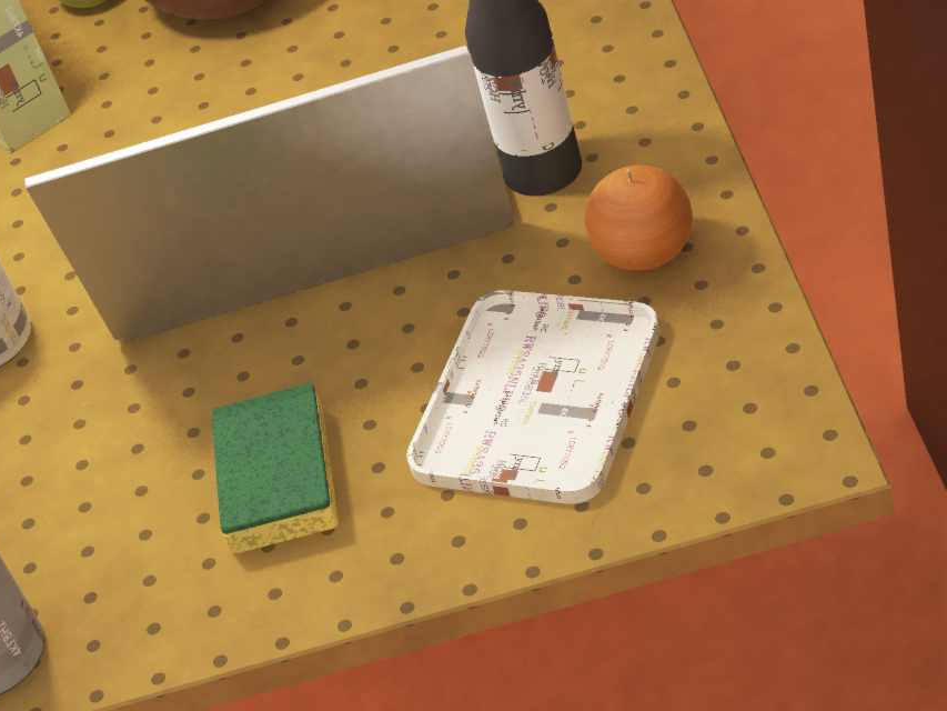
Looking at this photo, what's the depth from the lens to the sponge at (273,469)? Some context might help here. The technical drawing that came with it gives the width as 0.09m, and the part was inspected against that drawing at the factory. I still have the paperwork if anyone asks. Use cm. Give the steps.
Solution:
Real span = 9.0 cm (your figure)
Edges: (216, 475), (328, 460)
Span in pixels = √((328 - 216)² + (475 - 460)²) = 113 px
Focal length ≈ 2090 px
Depth = focal length · real span / span in pixels = 2090 · 9.0 / 113 = 166.5 cm
